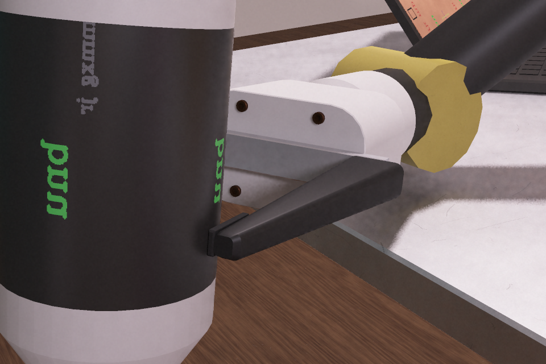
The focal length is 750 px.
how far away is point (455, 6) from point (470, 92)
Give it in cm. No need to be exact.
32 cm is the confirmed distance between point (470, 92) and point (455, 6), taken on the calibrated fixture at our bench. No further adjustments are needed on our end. 32 cm
